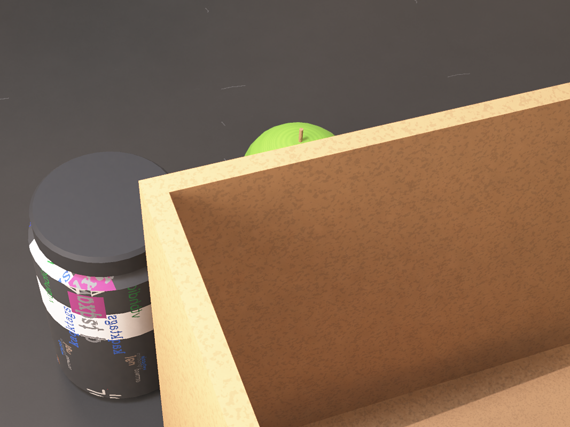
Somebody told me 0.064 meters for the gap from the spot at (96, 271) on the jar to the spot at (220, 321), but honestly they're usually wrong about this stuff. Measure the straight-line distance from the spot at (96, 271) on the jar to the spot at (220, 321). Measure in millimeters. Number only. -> 70
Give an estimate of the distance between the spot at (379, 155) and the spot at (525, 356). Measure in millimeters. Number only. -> 244
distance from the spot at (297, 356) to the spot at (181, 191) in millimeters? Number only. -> 151
